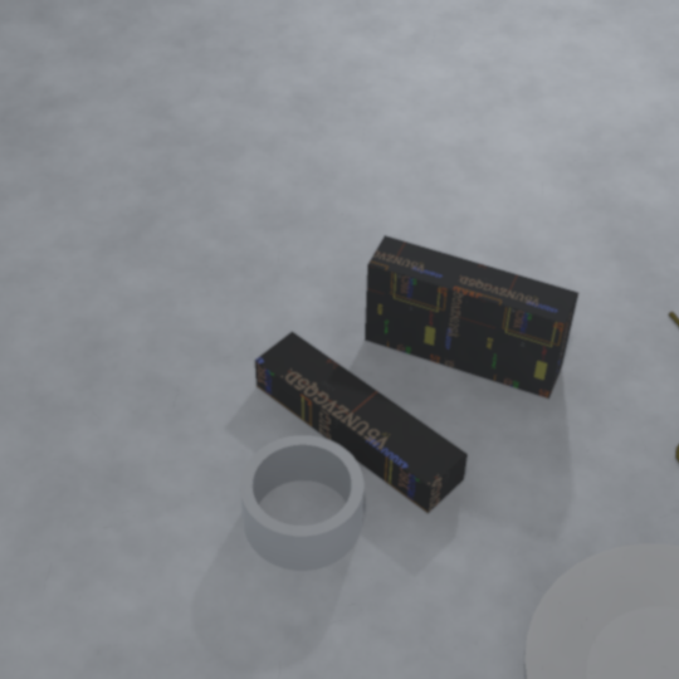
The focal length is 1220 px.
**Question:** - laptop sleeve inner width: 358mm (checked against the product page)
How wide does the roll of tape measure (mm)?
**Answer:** Somewhere near 91mm.

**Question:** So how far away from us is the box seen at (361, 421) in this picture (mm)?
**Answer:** Approximately 988mm.

